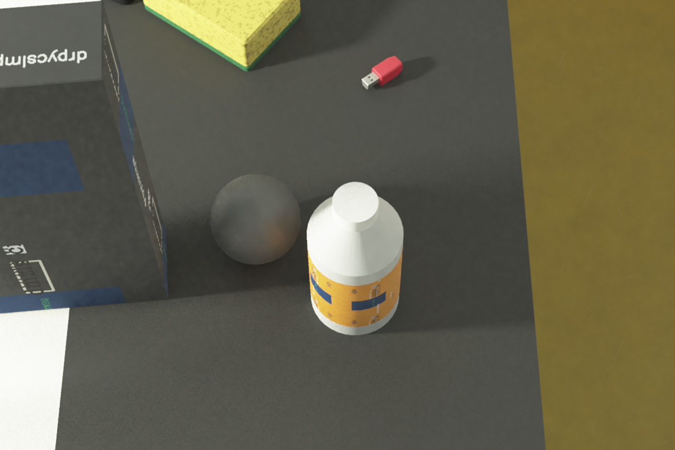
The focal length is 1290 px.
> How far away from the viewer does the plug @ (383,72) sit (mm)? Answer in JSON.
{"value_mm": 1038}
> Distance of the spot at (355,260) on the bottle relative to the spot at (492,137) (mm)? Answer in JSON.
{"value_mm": 224}
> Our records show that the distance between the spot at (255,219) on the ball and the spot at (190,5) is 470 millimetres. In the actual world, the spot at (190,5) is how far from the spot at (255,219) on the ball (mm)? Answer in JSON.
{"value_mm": 470}
